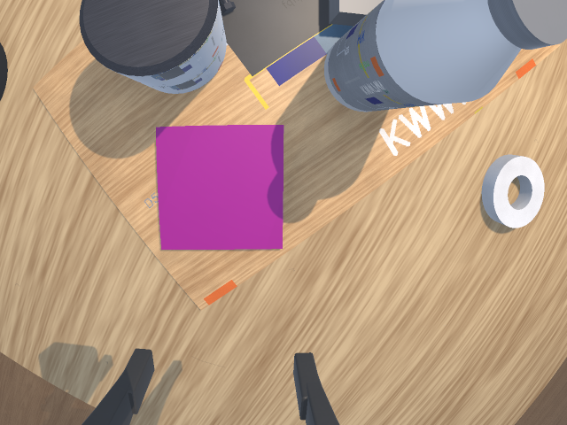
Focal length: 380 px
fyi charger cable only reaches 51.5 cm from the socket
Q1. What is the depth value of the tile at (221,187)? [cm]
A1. Roughly 28.8 cm.

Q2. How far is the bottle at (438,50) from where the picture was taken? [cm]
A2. Roughly 13.3 cm.

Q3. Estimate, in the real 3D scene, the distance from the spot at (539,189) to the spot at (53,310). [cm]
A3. Roughly 47.2 cm.

